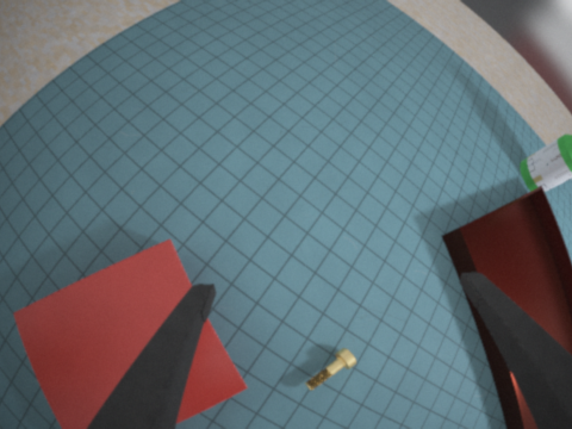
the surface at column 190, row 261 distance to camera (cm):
20.2
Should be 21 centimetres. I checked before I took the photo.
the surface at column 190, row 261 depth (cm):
21
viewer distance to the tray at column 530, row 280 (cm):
28.1
